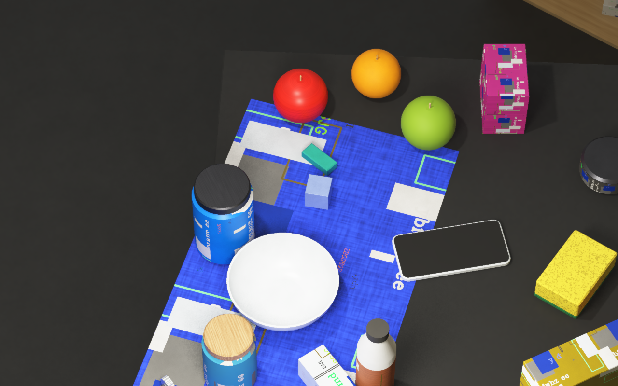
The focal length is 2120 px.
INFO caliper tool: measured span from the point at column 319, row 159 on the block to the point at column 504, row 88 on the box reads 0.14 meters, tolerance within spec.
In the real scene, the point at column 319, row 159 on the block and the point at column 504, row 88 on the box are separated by 0.14 meters, point to point.
